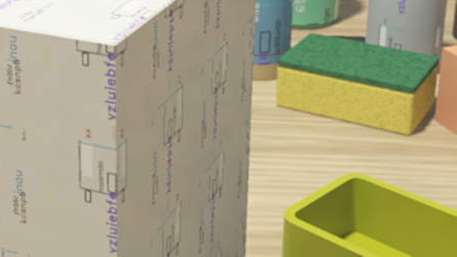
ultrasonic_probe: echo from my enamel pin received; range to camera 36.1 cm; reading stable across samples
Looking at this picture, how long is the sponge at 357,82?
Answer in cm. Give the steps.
Depth ≈ 78.1 cm
Edges: (278, 68), (433, 97)
Size in pixels = √((433 - 278)² + (97 - 68)²) = 158 px
Focal length ≈ 990 px
True size = depth × size in pixels / focal length = 78.1 × 158 / 990 = 12.5 cm
